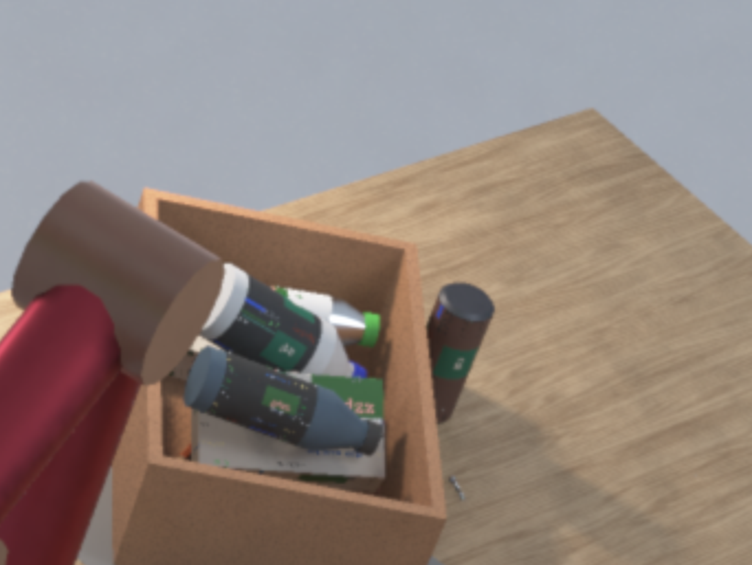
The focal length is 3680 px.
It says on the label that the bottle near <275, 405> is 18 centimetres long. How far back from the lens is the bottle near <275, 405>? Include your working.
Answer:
Actual size = 18.0 cm, as given
Endpoints: (189, 373), (379, 442)
Apparent size = √((379 - 189)² + (442 - 373)²) = 202 px
Depth = focal length × actual size / apparent size = 3680 × 18.0 / 202 = 327.9 cm
